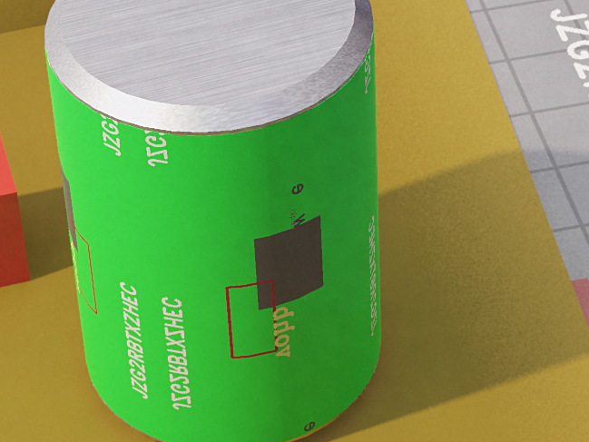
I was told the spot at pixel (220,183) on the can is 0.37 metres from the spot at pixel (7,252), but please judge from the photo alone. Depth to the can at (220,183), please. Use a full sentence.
The depth of the can at (220,183) is 0.565 metres.
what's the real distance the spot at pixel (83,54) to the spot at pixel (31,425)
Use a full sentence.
The Euclidean distance from the spot at pixel (83,54) to the spot at pixel (31,425) measures 0.113 metres.
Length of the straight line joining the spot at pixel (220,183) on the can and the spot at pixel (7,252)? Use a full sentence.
Going straight from the spot at pixel (220,183) on the can to the spot at pixel (7,252) covers 0.119 metres.
